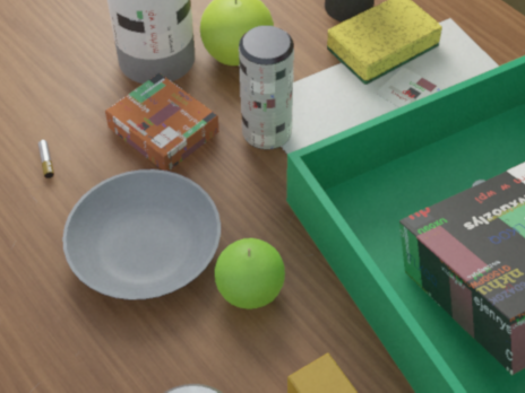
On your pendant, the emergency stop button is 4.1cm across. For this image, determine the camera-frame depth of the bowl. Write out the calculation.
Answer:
True span: about 14.6 cm
Edges: (63, 234), (220, 234)
Span in the image = 220 - 63 = 157 px
Focal length: about 940 px
Depth = focal length * true span / span in the image = 940 * 14.6 / 157 = 87.4 cm
